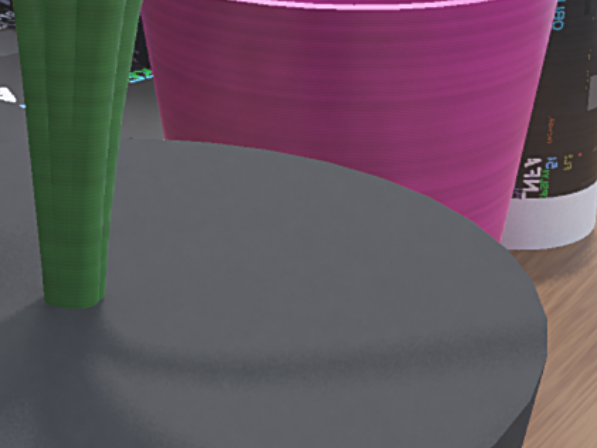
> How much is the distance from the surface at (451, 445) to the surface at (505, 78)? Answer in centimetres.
16.7 centimetres
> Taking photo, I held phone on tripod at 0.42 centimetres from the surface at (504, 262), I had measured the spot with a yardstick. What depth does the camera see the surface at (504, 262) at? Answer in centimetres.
0.42 centimetres can't be right. It looks like about 16.5 centimetres.
